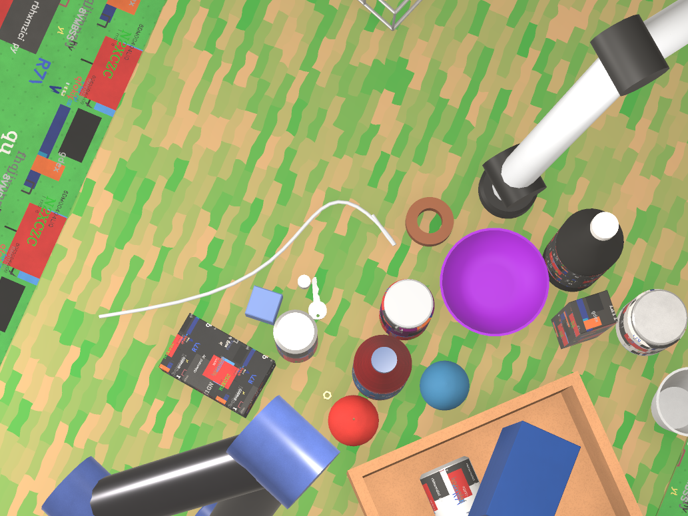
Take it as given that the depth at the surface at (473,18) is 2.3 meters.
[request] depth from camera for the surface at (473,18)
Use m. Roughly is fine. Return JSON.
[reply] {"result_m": 2.3}
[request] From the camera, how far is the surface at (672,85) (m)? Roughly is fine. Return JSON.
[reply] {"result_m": 2.3}
